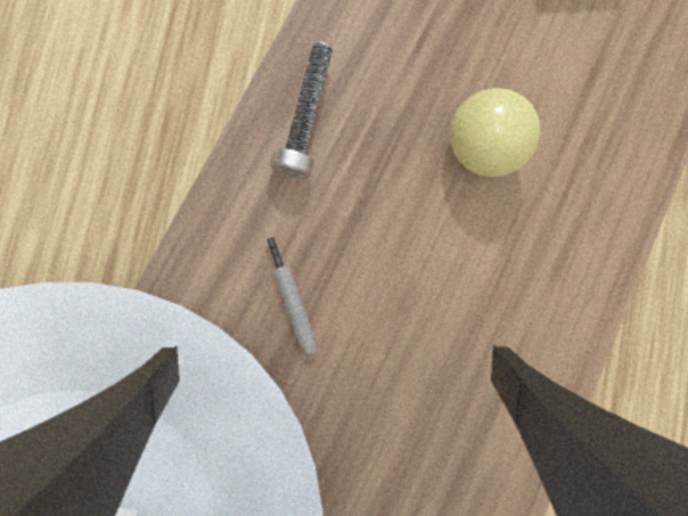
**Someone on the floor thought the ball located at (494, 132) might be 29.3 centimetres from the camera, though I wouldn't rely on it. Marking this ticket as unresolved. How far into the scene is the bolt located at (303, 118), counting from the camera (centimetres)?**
26 centimetres.

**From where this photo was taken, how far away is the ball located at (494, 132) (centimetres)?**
25.2 centimetres.

